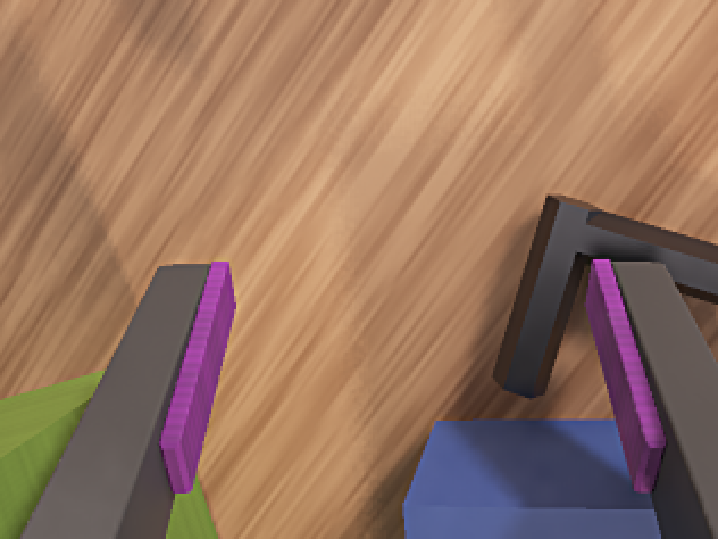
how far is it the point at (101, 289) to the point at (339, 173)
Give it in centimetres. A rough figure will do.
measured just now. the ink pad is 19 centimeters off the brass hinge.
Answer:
About 4 centimeters
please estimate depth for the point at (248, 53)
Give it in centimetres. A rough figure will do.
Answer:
About 12 centimeters
